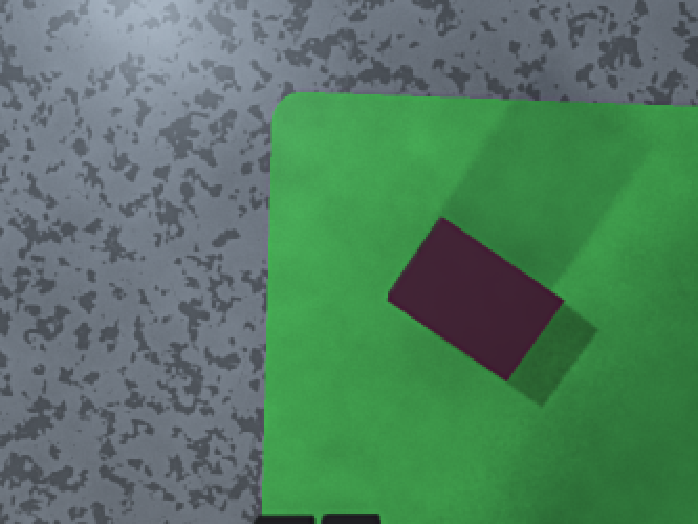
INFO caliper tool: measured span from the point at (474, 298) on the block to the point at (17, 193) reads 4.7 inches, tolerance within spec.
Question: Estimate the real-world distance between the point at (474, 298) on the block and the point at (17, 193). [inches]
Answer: 4.7 inches

